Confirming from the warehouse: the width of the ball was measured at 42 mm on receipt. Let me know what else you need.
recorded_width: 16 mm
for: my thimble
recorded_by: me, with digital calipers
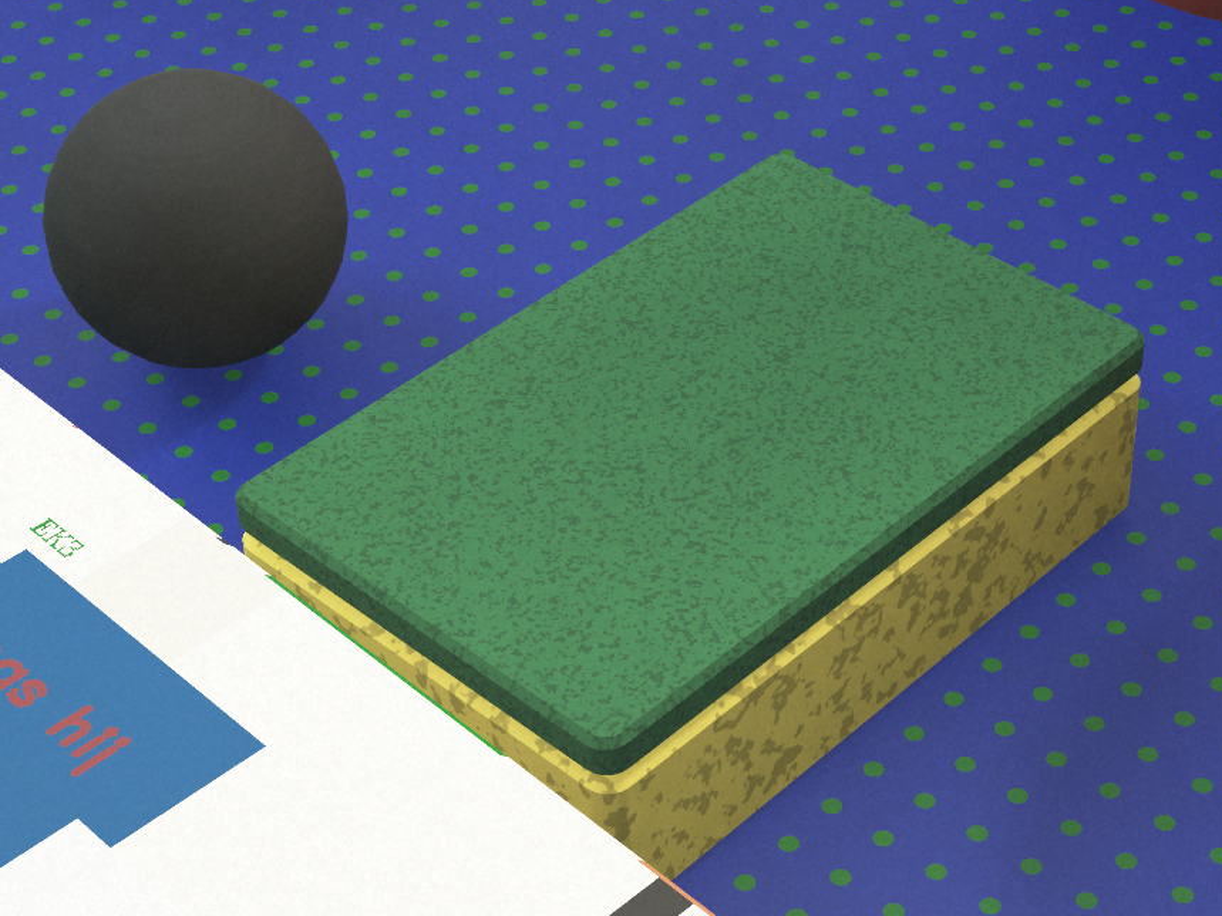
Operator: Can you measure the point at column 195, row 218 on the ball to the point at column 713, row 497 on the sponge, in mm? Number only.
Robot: 90
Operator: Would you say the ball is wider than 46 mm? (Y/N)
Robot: N
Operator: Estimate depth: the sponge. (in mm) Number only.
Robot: 336
